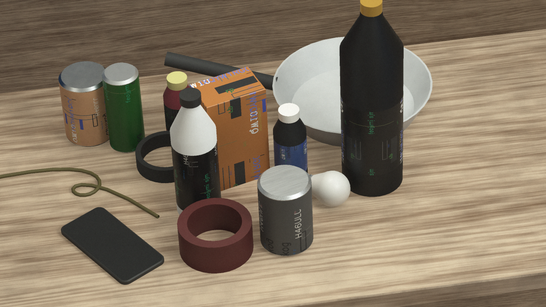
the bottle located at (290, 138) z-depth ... 271 cm
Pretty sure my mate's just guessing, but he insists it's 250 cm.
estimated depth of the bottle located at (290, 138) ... 271 cm
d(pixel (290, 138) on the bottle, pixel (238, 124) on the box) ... 8 cm
